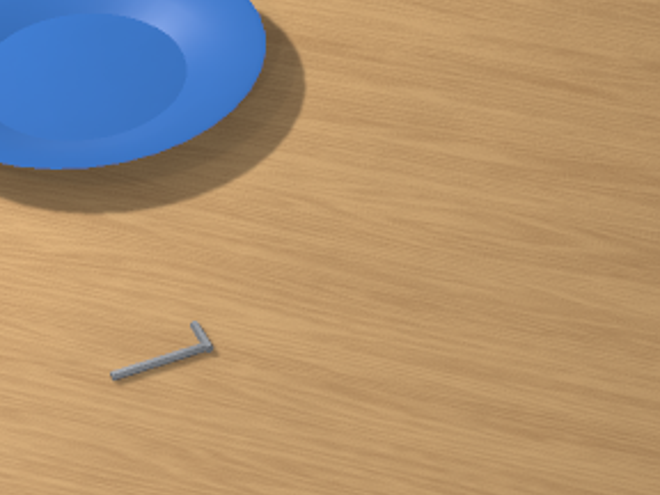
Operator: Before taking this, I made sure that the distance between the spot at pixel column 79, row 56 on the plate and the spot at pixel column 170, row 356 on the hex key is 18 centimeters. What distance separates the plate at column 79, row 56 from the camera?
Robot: 108 centimeters
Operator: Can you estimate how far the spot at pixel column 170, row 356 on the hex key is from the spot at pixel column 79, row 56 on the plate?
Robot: 18 centimeters
